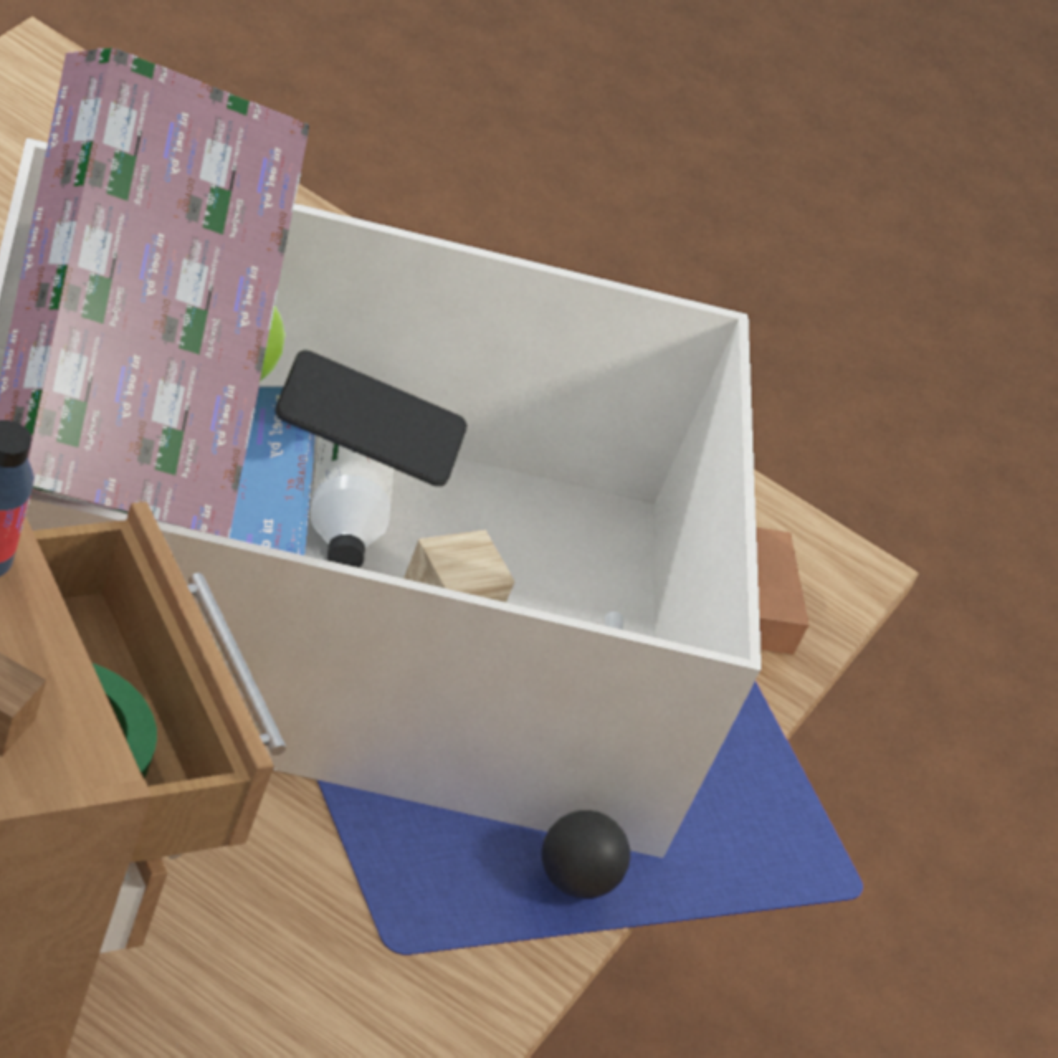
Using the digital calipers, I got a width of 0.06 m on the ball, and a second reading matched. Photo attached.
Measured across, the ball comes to 0.06 m.
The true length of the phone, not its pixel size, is 0.13 m.
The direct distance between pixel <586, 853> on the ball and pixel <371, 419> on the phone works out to 0.35 m.
